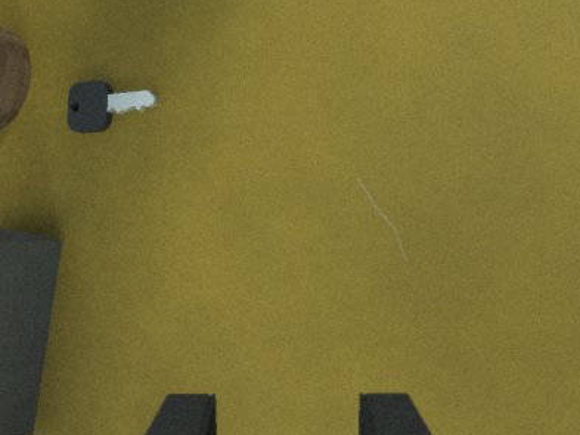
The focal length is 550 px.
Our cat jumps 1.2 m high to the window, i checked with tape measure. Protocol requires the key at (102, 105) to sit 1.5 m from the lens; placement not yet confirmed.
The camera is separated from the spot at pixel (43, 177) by 0.232 m.
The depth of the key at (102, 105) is 0.216 m.
